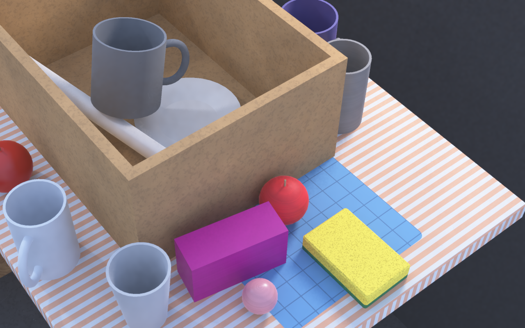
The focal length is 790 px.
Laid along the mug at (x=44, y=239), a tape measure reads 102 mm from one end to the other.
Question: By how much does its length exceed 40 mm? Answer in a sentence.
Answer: That comes to 62 mm.

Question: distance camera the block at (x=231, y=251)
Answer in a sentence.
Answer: Measured from the camera, the block at (x=231, y=251) is 741 mm away.

